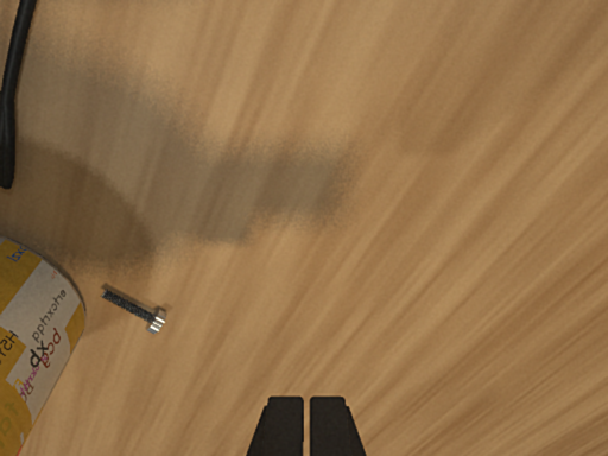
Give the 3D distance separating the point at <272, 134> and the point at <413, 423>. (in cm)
17.3 centimeters.
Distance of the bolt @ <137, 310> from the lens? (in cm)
17.3 centimeters.
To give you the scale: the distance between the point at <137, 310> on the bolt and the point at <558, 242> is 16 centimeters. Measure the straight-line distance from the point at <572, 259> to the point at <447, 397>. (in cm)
9.3 centimeters.
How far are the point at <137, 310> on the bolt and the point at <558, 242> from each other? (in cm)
16 centimeters.
